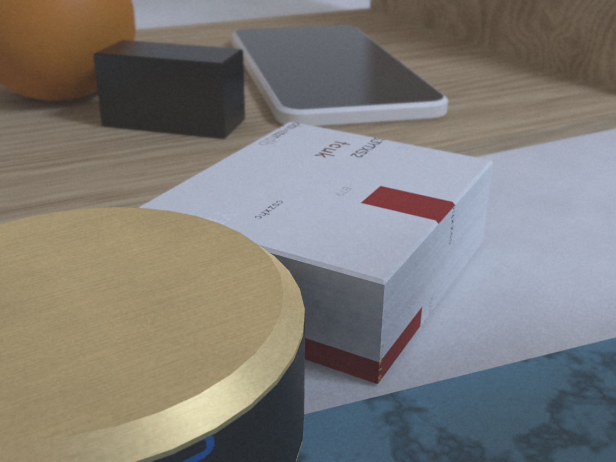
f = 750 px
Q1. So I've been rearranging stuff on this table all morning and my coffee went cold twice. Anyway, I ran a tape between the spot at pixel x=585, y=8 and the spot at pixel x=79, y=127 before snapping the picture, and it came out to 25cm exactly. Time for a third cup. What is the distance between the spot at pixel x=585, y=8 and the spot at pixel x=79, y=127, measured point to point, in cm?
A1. 25

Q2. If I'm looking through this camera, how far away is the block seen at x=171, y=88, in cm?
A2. 29.7

